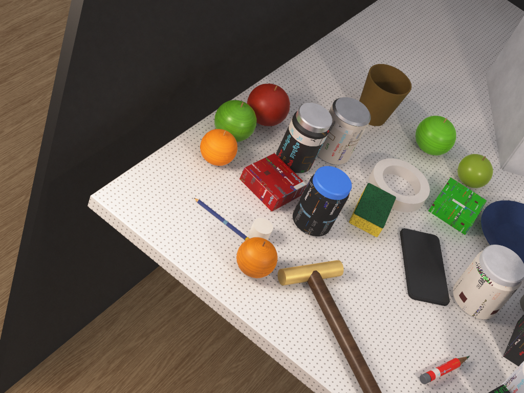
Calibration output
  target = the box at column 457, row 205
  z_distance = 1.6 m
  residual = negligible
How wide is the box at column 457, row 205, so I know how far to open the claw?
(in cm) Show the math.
Depth = 160.0 cm (as stated)
Edge pixels: (439, 194), (476, 217)
Span in pixels = √((476 − 439)² + (217 − 194)²) = 44 px
Focal length ≈ 930 px
Real span = depth × span in pixels / focal length = 160.0 × 44 / 930 = 7.6 cm
